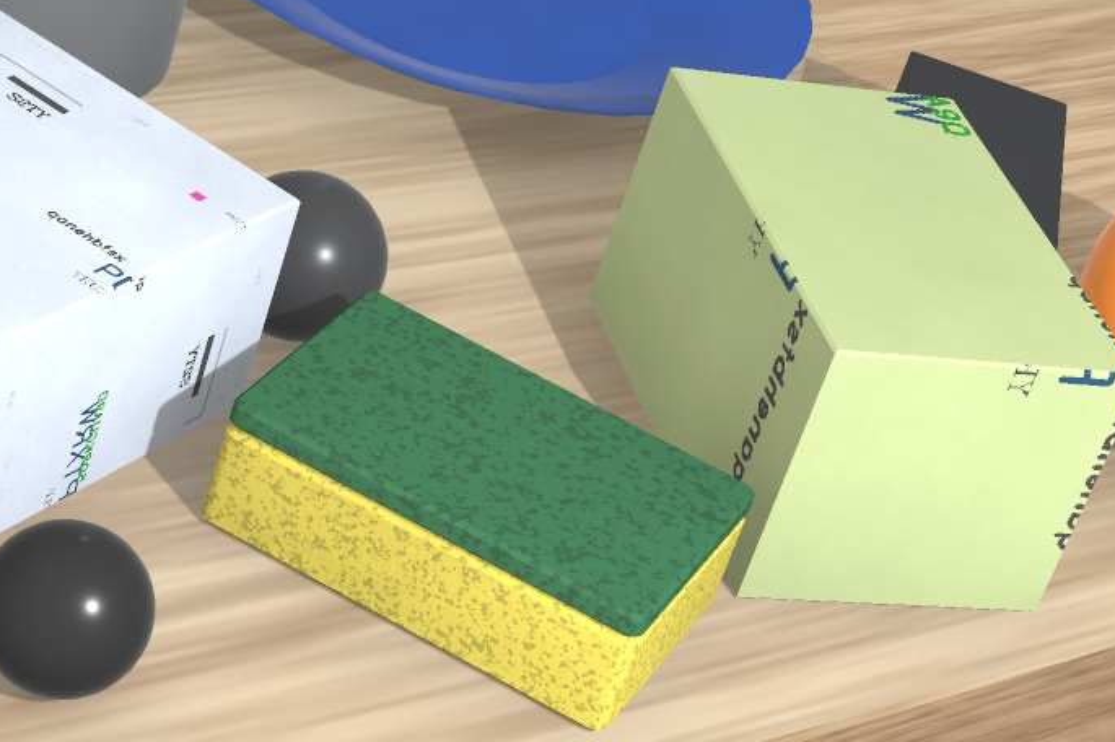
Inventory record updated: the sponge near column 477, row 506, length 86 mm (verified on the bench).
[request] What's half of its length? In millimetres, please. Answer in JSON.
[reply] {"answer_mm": 43}
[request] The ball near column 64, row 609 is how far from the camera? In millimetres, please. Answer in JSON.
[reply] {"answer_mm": 529}
